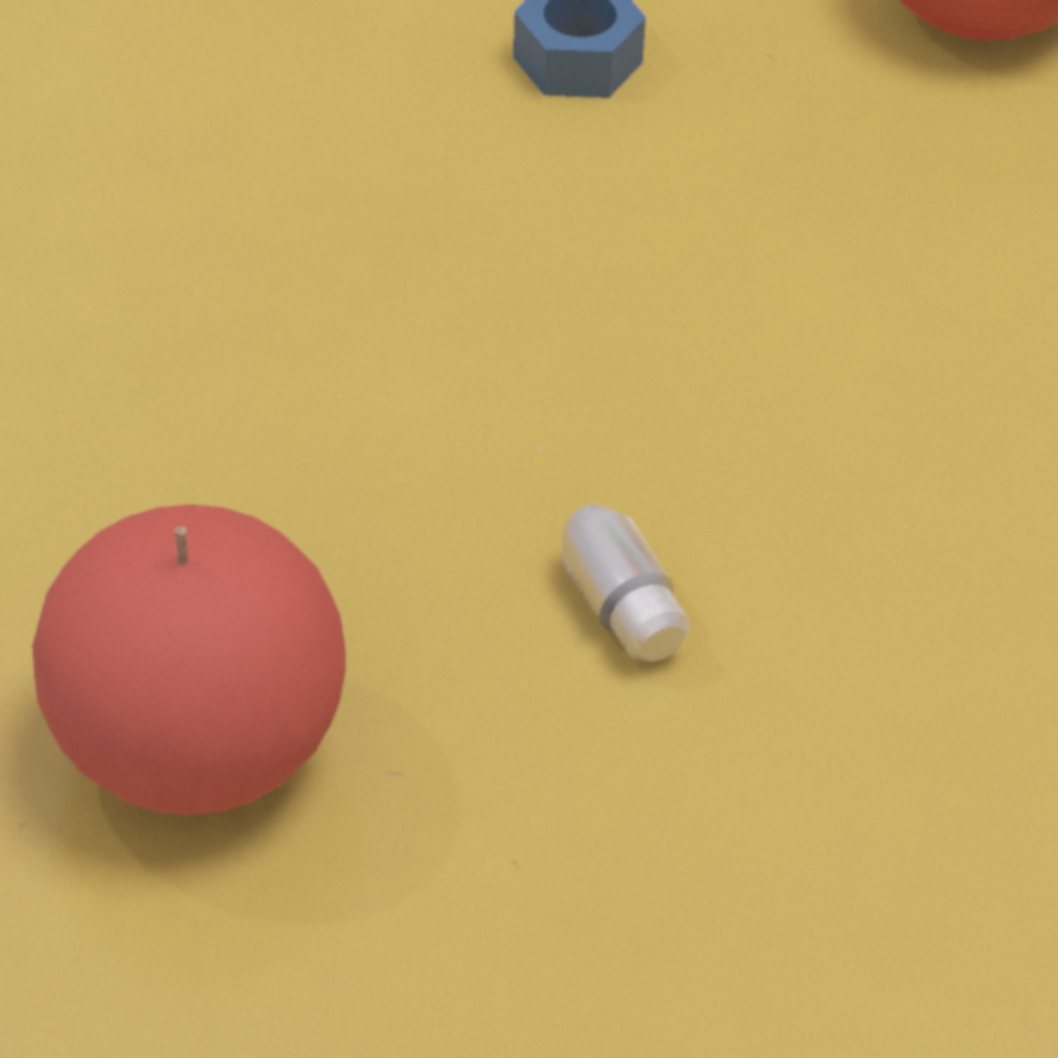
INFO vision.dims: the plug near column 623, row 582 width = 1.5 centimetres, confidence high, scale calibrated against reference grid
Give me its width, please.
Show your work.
Physical size = 1.5 cm (as stated)
There's nothing to calculate: the width is 1.5 cm.
